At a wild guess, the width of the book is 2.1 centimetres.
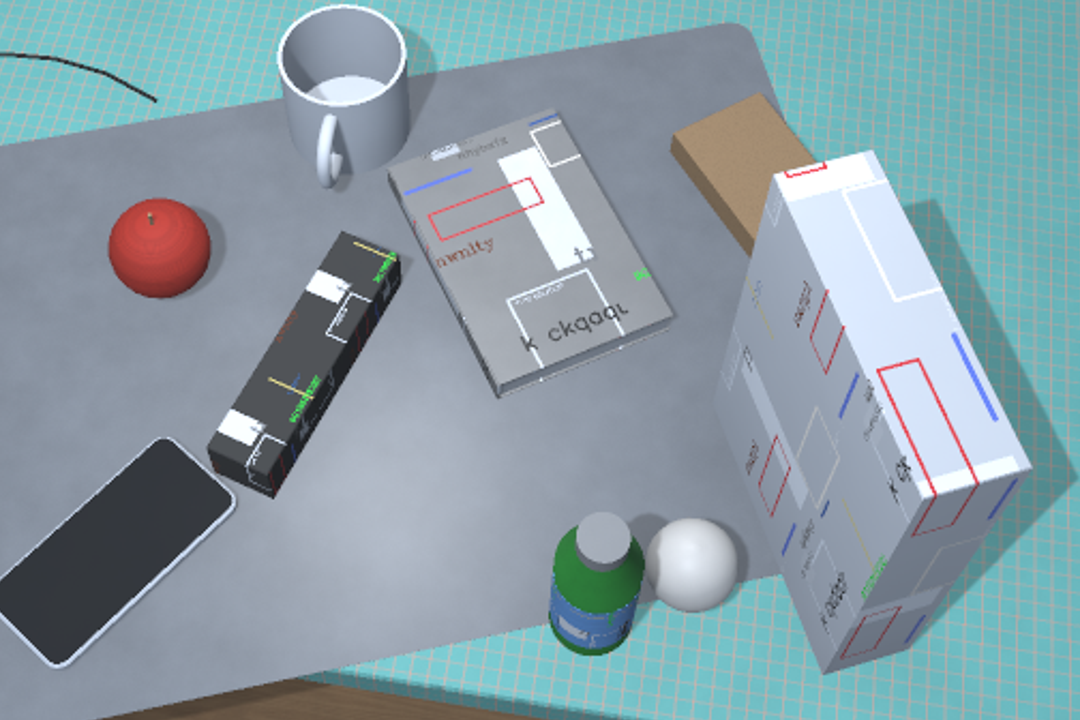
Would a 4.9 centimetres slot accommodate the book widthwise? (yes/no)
No.
